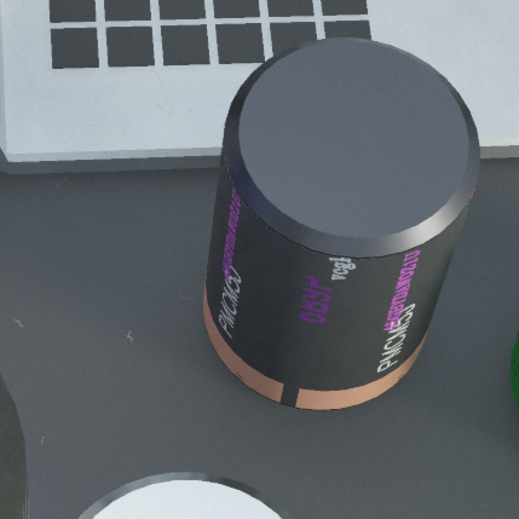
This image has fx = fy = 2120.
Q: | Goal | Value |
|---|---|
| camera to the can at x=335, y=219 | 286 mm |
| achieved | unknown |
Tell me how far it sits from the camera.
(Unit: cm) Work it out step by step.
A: Real span: about 7.1 cm
Edges: (215, 209), (456, 239)
Span in the image = sqrt((456 - 215)^2 + (239 - 209)^2) = 243 px
Depth = focal length * real span / span in the image = 2120 * 7.1 / 243 = 61.9 cm
